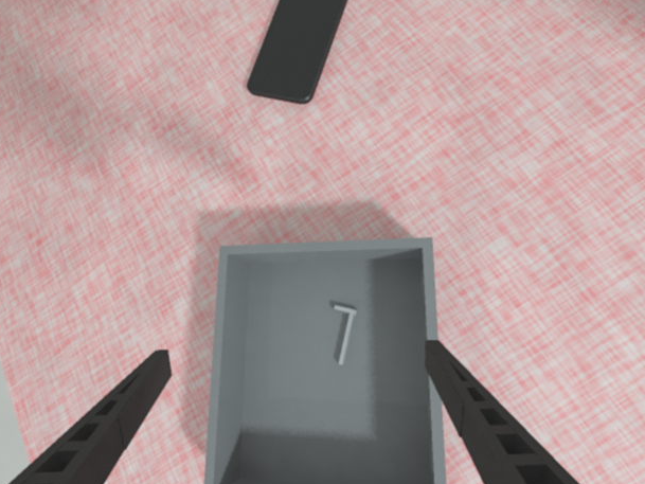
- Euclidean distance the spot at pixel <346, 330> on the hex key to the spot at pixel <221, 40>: 0.325 m
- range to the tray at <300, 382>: 0.303 m
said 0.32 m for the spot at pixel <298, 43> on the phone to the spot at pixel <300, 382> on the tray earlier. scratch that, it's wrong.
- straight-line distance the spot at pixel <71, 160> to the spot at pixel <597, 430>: 0.529 m
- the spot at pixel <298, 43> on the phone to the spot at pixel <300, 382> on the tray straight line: 0.312 m
